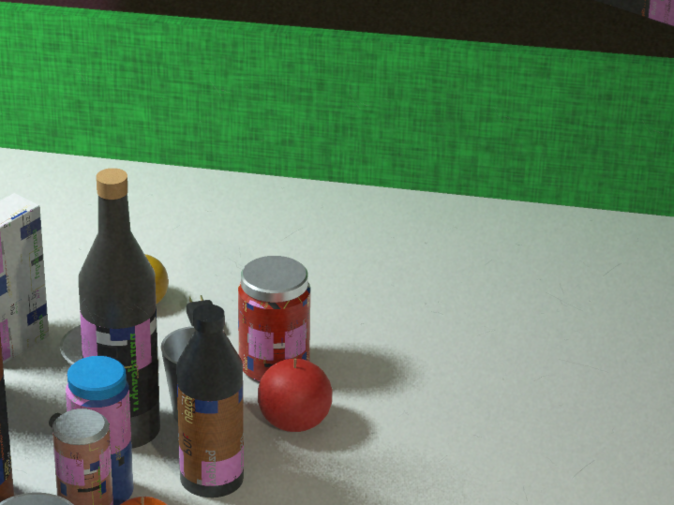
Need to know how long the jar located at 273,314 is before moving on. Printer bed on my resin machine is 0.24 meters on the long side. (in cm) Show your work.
Distance ≈ 220.2 cm
Edges: (274, 256), (274, 363)
Size in pixels = 363 - 256 = 107 px
Focal length ≈ 2110 px
Real size = distance × size in pixels / focal length = 220.2 × 107 / 2110 = 11.2 cm
